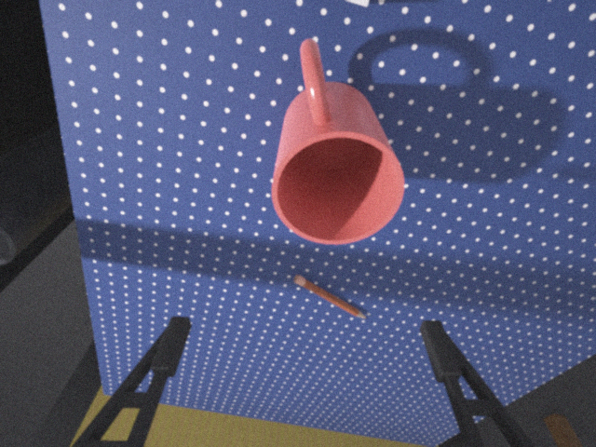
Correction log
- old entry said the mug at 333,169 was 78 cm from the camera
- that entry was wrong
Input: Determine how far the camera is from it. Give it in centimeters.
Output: 27.4
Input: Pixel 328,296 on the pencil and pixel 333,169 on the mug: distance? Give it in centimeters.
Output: 16.9
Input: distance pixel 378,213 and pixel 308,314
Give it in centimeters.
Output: 25.1
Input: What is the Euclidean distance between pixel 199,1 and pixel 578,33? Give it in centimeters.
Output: 25.8
